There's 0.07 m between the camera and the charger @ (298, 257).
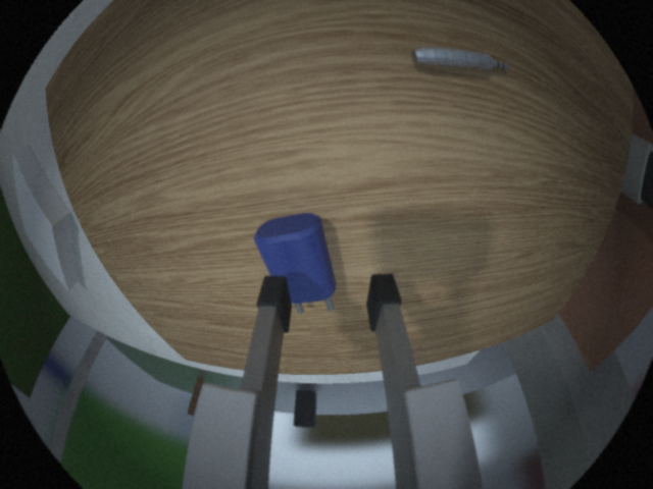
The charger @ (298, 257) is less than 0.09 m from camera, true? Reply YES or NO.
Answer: YES.
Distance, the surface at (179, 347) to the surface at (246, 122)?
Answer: 0.22 m.
